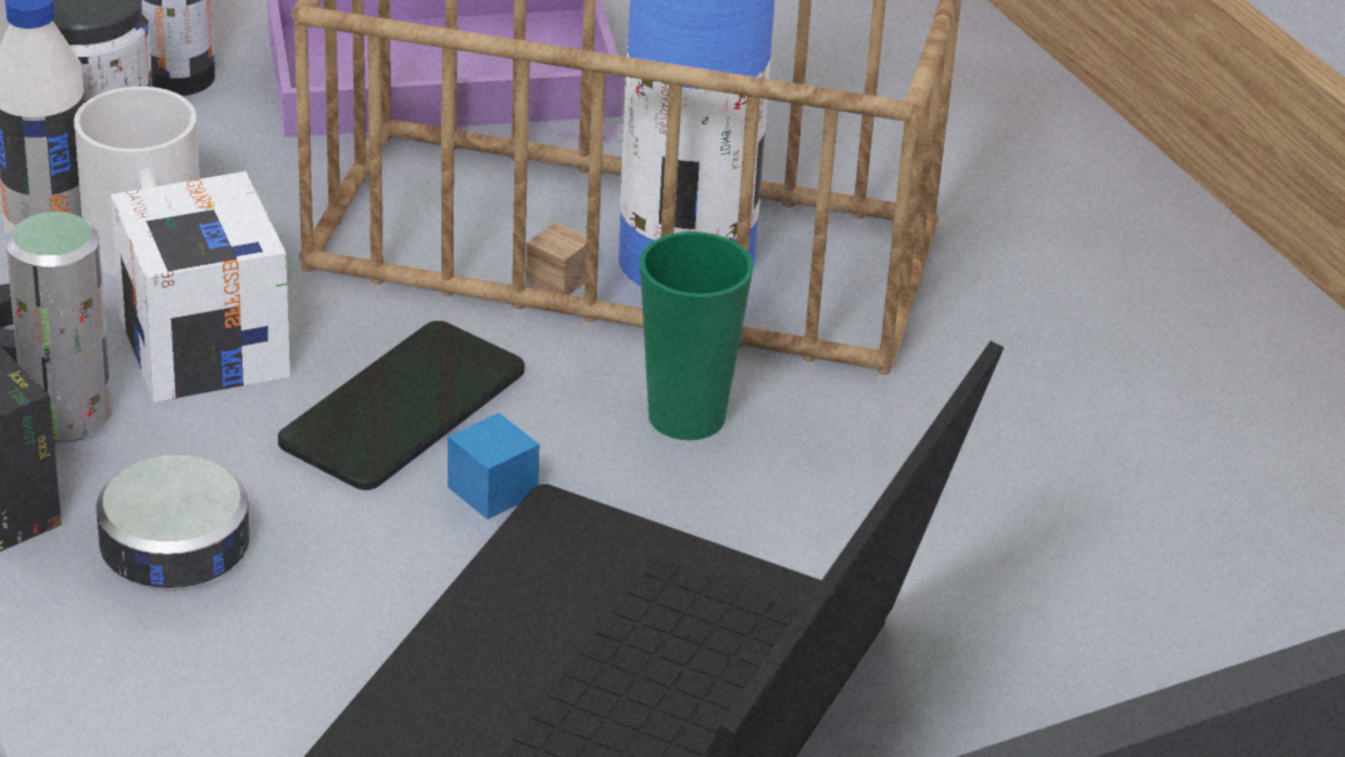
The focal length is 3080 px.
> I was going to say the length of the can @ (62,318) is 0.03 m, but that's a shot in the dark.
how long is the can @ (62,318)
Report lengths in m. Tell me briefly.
The span of the can @ (62,318) along its longest direction is 0.14 m.
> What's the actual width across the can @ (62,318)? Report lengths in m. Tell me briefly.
The can @ (62,318) measures 0.05 m across.
